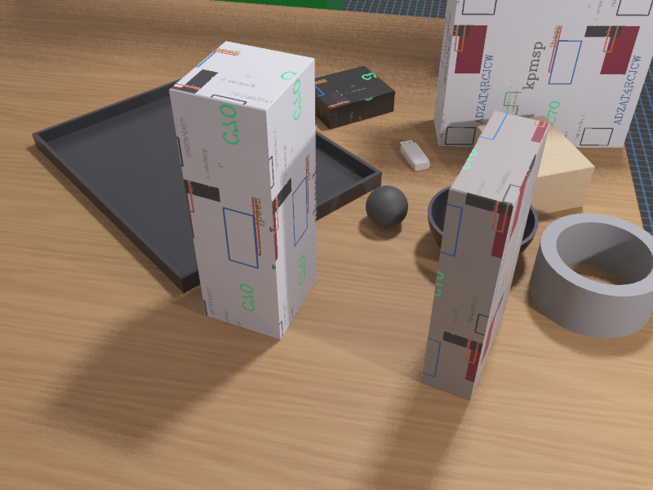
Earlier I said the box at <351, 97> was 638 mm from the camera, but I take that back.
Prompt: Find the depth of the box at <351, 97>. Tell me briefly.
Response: About 799 mm from the camera.

